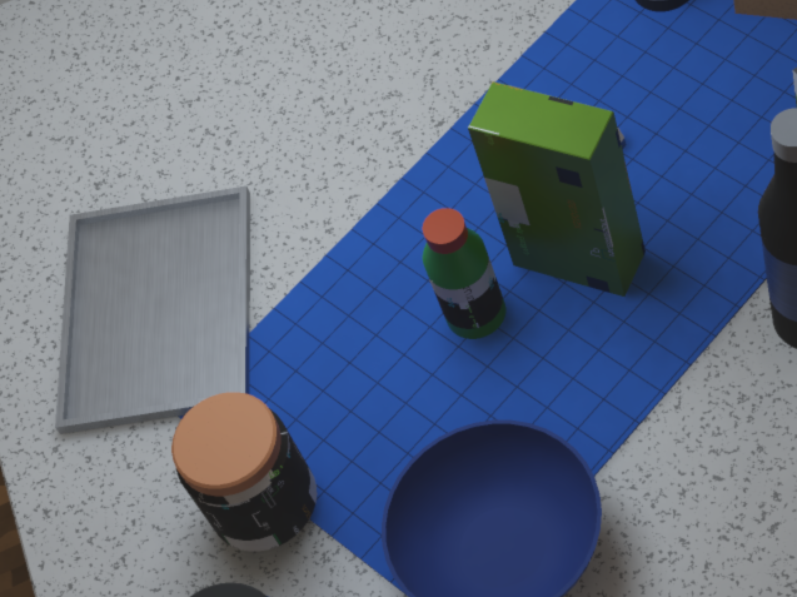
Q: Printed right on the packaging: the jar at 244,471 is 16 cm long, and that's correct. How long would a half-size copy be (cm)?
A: That would be 8 cm.
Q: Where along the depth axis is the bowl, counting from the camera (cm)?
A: 186 cm from the camera.
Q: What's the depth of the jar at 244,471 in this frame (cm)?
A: 178 cm from the camera.
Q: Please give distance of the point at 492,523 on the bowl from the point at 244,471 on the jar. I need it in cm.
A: I get 24 cm.
